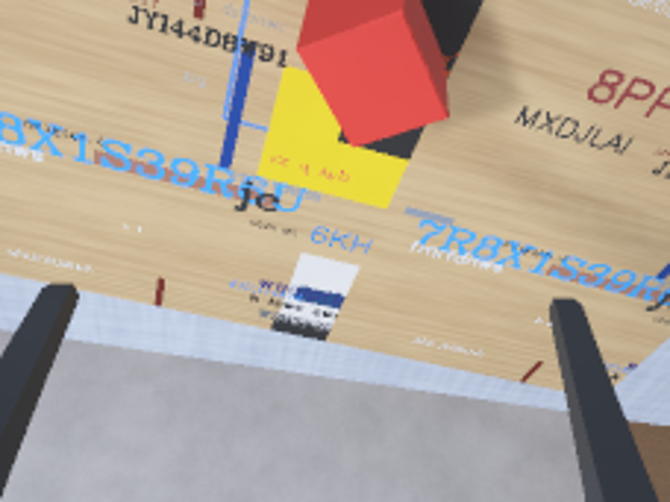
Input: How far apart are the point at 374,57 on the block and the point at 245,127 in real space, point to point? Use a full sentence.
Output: Measured point to point, the point at 374,57 on the block and the point at 245,127 are 8.2 centimeters apart.
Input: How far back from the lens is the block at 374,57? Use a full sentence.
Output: Measured from the camera, the block at 374,57 is 18.1 centimeters away.
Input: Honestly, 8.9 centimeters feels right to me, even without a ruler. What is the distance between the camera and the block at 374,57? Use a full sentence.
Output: The block at 374,57 has a depth from the camera of 18.1 centimeters.
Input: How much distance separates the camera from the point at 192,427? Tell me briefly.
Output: The depth of the point at 192,427 is 65.1 centimeters.
